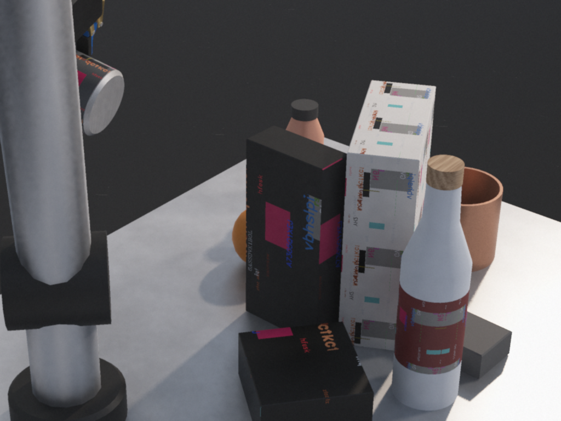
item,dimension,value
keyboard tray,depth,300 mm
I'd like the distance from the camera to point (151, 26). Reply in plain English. The range from the camera to point (151, 26) is 3581 mm.
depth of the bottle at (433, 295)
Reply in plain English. Seen from the camera, the bottle at (433, 295) lies at a depth of 1017 mm.
